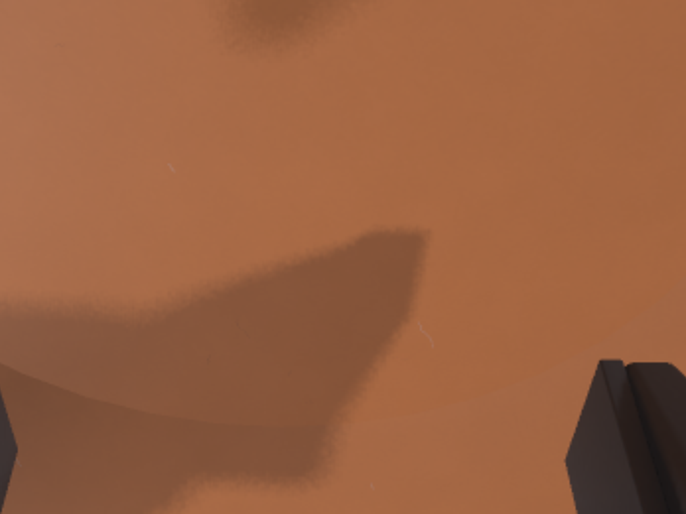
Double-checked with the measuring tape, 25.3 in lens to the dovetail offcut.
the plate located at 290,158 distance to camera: 4.9 in.
